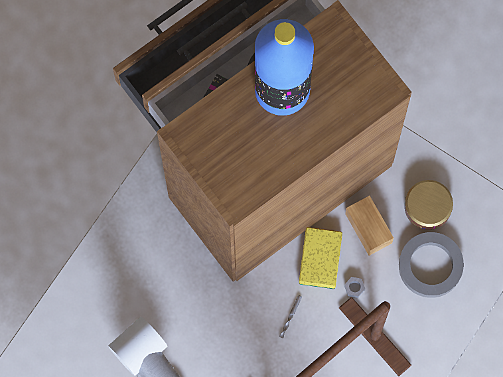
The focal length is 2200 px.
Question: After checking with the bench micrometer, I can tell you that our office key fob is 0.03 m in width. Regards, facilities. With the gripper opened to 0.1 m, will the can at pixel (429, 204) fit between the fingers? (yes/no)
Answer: yes

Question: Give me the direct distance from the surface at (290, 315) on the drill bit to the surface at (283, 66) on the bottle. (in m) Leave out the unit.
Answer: 0.77

